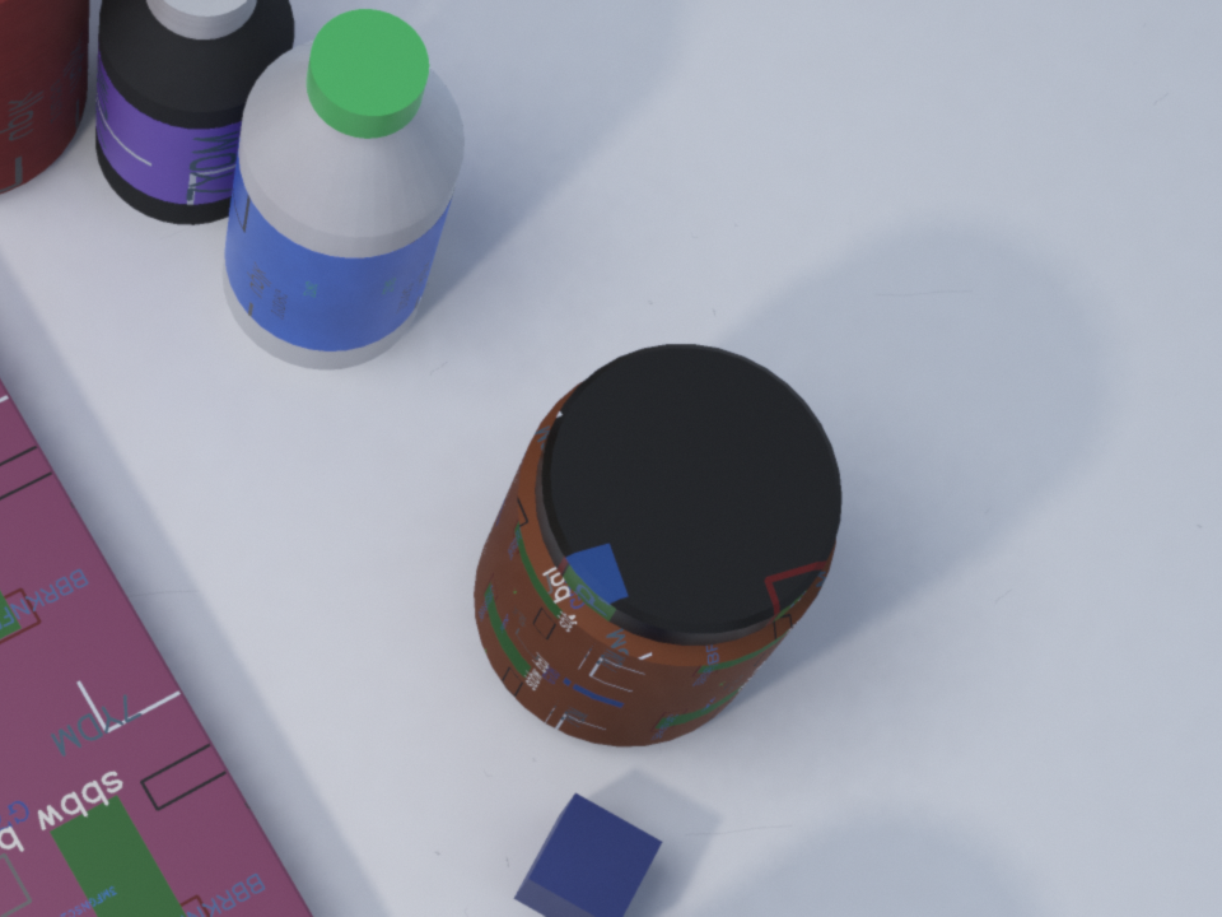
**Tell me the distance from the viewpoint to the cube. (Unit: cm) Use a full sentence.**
The camera is separated from the cube by 79 centimetres.

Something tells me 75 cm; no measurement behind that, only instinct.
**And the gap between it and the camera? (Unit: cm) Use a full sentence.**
The cube has a depth from the camera of 79 centimetres.

